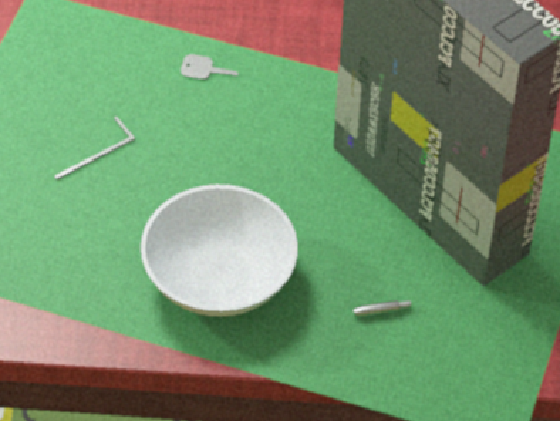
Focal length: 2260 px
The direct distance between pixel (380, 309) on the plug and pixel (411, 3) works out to 0.3 m.
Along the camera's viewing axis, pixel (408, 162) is 1.9 m out.
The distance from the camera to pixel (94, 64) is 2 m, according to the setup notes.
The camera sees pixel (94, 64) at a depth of 2 m.
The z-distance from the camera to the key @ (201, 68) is 2 m.
